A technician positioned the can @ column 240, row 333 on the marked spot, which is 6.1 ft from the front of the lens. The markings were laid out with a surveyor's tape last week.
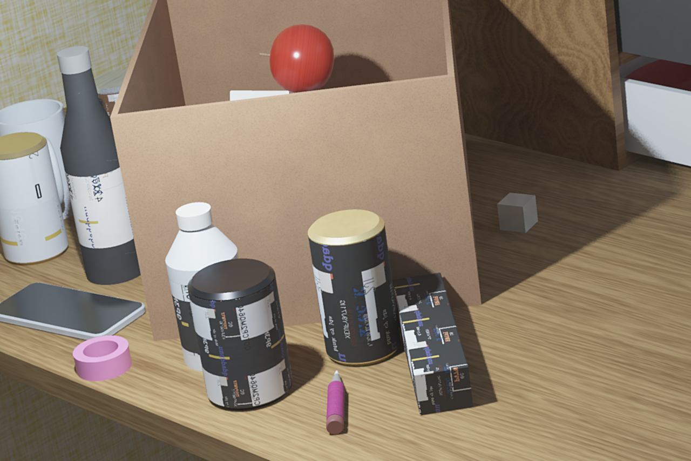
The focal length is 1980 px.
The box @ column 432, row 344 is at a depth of 6.1 ft.
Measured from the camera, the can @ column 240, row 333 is 6.1 ft away.
